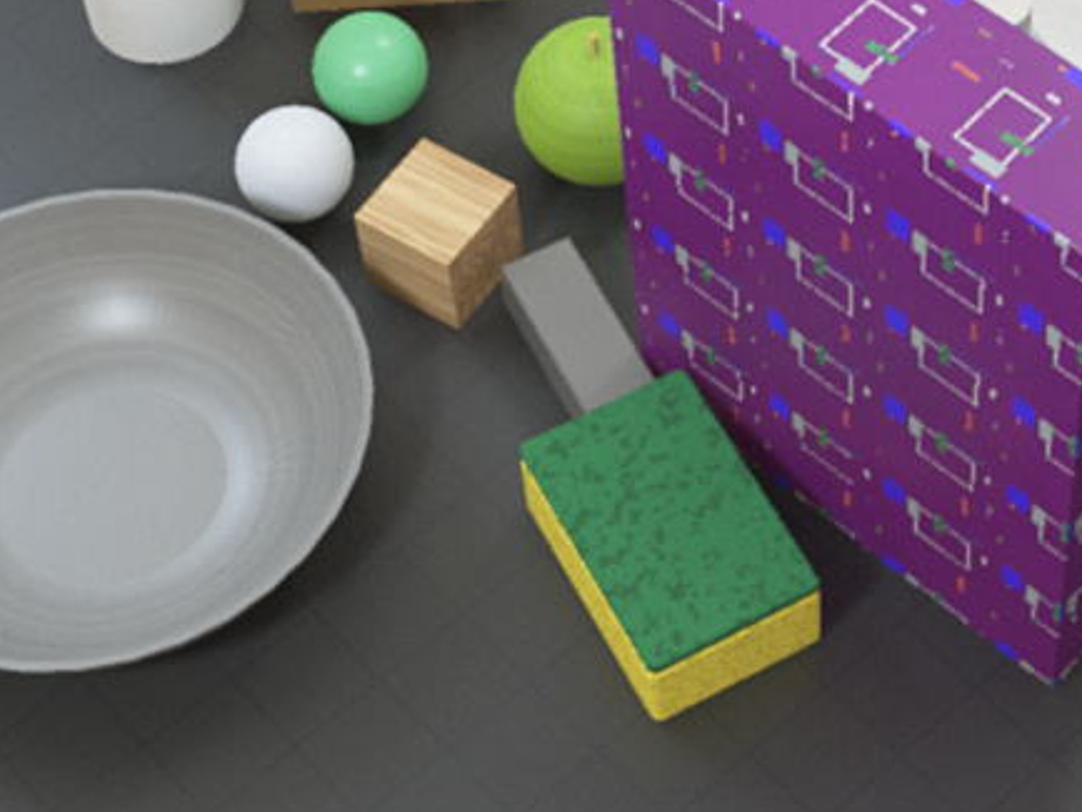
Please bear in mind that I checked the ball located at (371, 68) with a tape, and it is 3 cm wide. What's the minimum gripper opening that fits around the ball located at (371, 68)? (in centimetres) 3 cm
